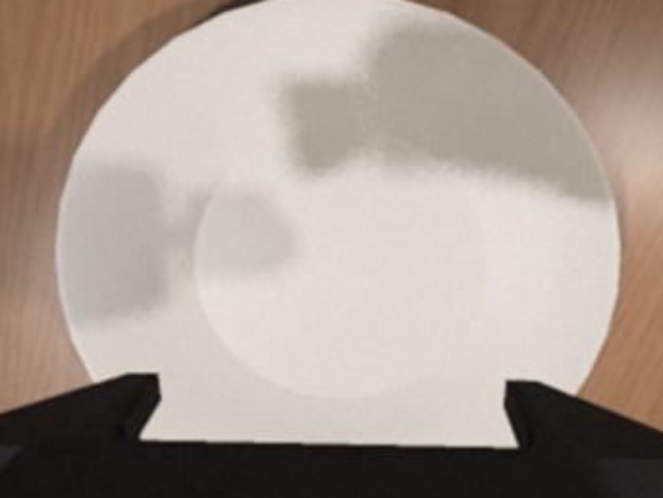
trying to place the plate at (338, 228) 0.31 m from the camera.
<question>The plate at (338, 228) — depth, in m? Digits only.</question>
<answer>0.23</answer>
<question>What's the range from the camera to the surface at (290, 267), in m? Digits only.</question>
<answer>0.23</answer>
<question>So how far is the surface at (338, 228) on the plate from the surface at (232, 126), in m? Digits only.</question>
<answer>0.06</answer>
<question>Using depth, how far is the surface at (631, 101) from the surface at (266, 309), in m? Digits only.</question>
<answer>0.18</answer>
